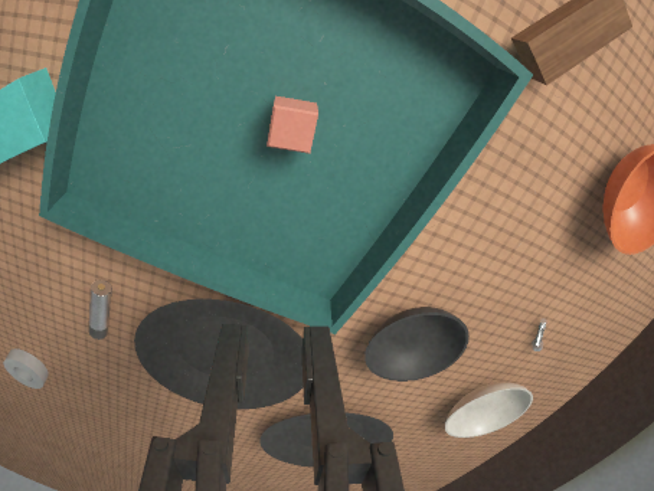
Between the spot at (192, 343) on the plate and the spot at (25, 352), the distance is 26.4 cm.
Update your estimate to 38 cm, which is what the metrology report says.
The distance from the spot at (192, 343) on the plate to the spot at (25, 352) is 38 cm.
